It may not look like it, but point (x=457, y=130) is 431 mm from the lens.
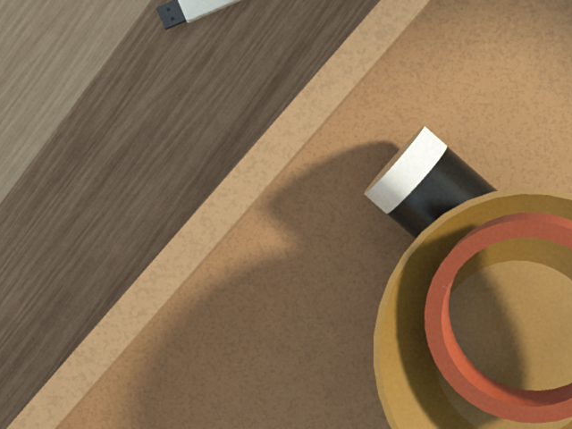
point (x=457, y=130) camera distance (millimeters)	431
